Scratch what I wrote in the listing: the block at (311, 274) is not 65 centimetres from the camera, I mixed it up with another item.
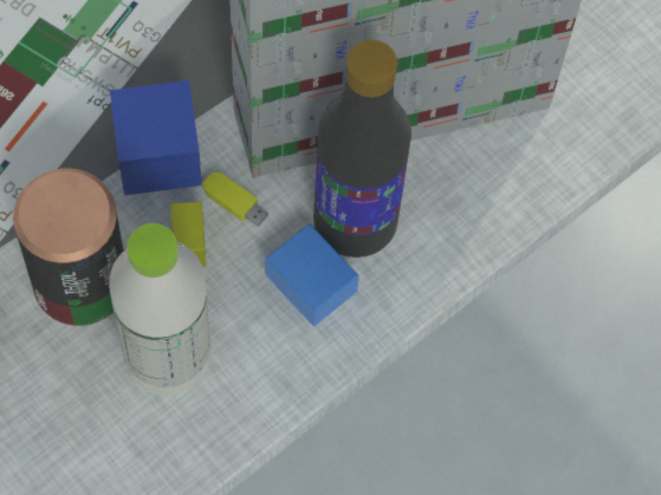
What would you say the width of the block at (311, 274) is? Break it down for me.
Depth: about 132.6 cm
Edges: (284, 244), (339, 305)
Size in pixels = sqrt((339 - 284)^2 + (305 - 244)^2) = 82 px
Focal length: about 1940 px
Actual size = depth * size in pixels / focal length = 132.6 * 82 / 1940 = 5.6 cm
